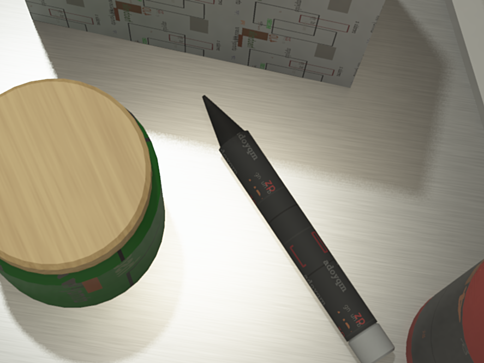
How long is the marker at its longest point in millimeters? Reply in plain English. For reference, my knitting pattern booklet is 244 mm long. Along its longest axis, the marker measures 146 mm.
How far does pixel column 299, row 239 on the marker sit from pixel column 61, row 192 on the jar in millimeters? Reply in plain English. Pixel column 61, row 192 on the jar and pixel column 299, row 239 on the marker are 127 mm apart.
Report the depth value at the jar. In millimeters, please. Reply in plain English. In camera coordinates, the jar has a depth of 473 mm.
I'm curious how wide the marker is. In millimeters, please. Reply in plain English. Width-wise, the marker comes in at 16 mm.
